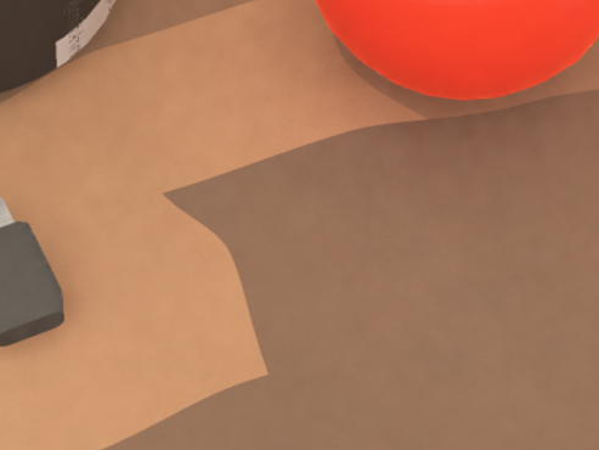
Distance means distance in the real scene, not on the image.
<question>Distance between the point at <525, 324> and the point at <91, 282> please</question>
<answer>approx. 101mm</answer>
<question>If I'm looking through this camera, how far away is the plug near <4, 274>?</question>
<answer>approx. 680mm</answer>
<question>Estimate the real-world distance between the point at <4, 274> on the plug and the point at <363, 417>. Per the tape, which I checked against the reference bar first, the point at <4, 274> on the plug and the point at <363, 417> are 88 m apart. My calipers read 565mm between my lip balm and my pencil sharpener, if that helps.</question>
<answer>I think there's been a mix-up: it looks like 88mm, not 88 m.</answer>
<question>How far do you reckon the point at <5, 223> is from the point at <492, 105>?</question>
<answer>approx. 122mm</answer>
